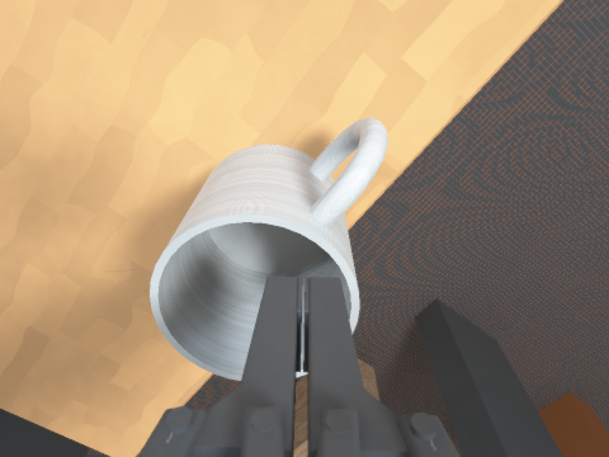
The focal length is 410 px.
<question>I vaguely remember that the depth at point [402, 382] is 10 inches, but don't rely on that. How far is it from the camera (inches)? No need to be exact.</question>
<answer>63 inches</answer>
